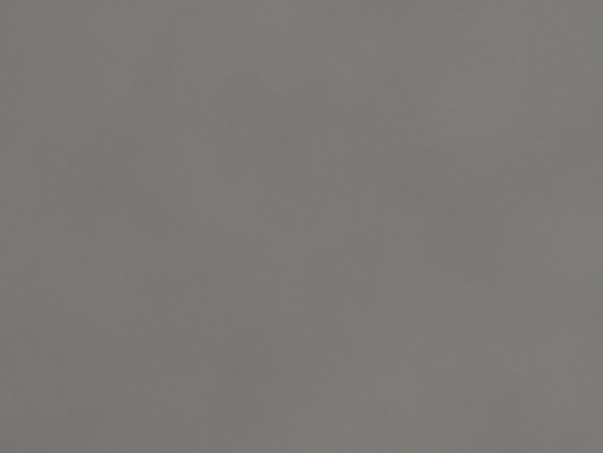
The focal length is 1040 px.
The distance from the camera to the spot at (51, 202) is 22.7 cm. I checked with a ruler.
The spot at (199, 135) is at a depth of 22.3 cm.
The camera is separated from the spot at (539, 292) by 21.7 cm.
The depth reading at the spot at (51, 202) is 22.7 cm.
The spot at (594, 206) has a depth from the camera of 21.5 cm.
